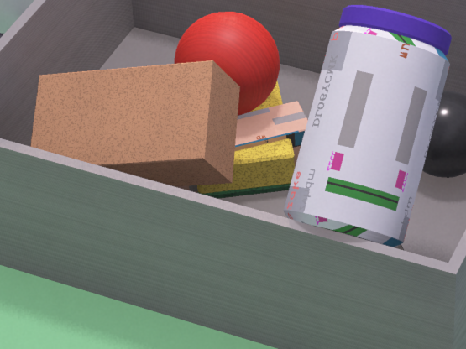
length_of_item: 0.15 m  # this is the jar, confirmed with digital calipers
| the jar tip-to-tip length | 0.15 m |
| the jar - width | 0.08 m |
